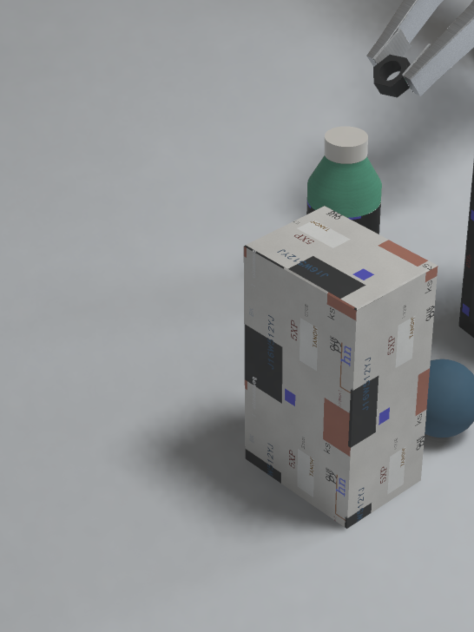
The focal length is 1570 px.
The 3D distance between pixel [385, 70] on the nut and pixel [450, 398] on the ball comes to 28.6 cm.
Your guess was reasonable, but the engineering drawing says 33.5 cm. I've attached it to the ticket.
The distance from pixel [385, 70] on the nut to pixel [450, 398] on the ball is 33.5 cm.
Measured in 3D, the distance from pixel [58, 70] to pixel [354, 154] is 54 cm.
